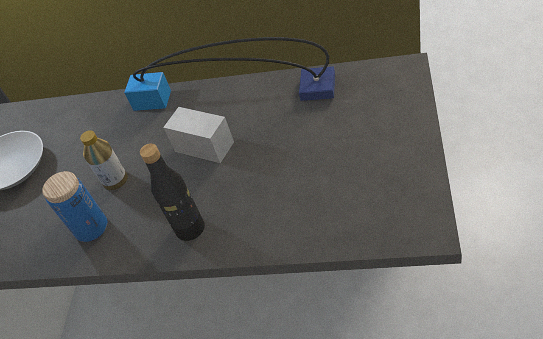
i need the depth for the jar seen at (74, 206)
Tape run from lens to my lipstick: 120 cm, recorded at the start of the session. It's 113.1 cm away.
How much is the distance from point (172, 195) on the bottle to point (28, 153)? 53.3 cm
